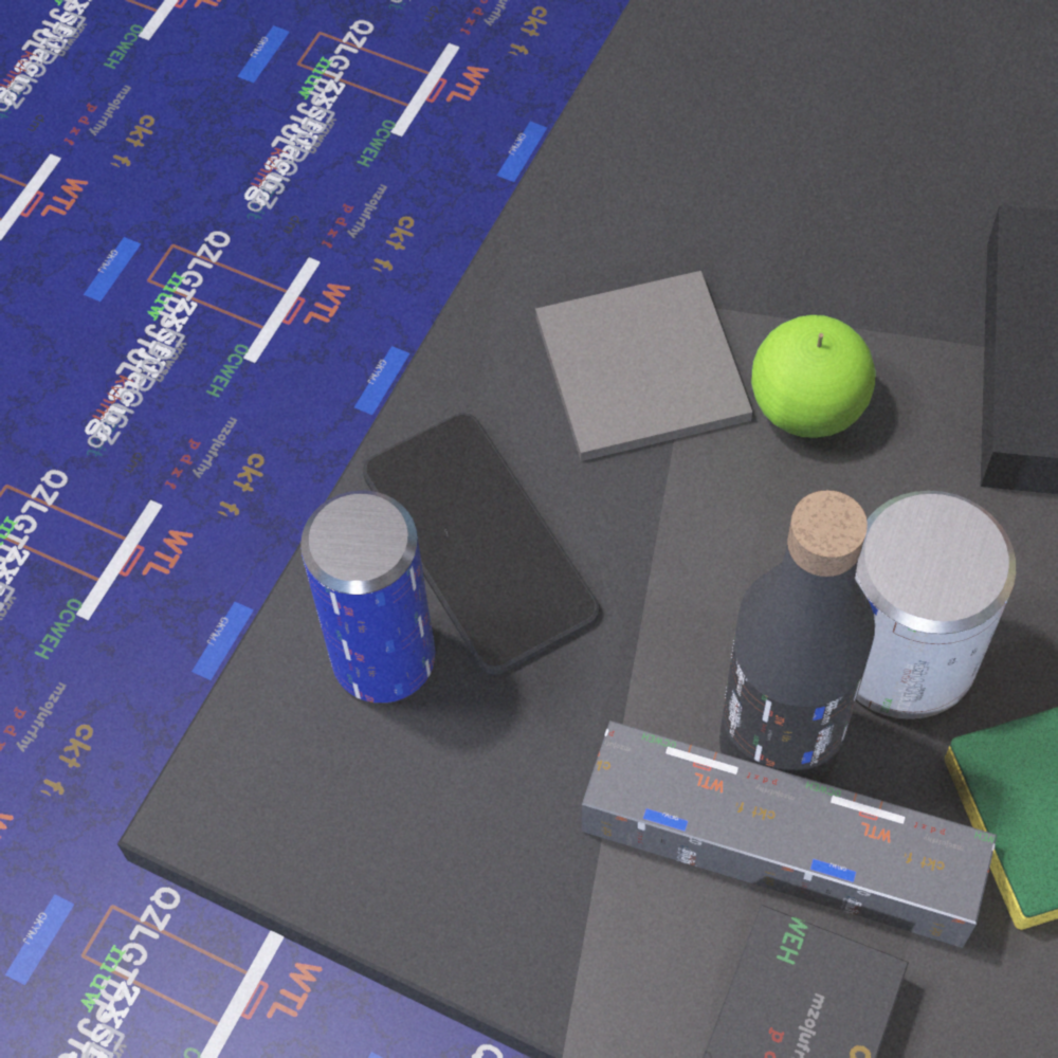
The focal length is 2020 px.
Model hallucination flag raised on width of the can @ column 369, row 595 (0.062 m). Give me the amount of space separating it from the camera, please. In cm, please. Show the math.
Actual span ≈ 5.2 cm
Edge pixels: (315, 605), (425, 588)
Span in the image = √((425 - 315)² + (605 - 588)²) = 111 px
Distance from the camera = focal length × actual span / span in the image = 2020 × 5.2 / 111 = 94.6 cm
